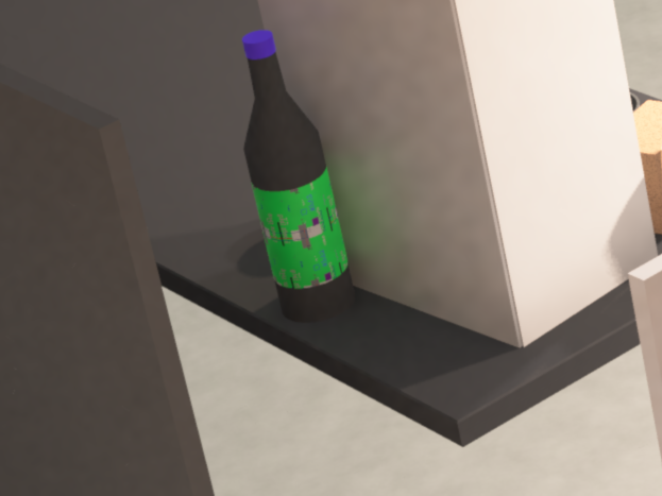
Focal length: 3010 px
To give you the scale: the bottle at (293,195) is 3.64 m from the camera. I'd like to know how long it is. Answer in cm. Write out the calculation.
Depth ≈ 364.0 cm, as given
Edge pixels: (256, 31), (322, 320)
Apparent span = √((322 - 256)² + (320 - 31)²) = 296 px
True span = depth × apparent span / focal length = 364.0 × 296 / 3010 = 35.8 cm
